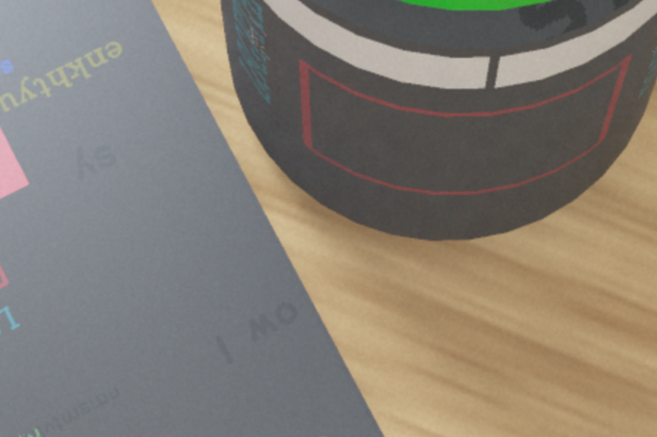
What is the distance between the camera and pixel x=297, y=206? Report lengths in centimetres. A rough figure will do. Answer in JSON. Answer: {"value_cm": 49}
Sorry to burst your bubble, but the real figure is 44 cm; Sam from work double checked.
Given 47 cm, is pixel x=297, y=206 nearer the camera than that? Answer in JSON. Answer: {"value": true}
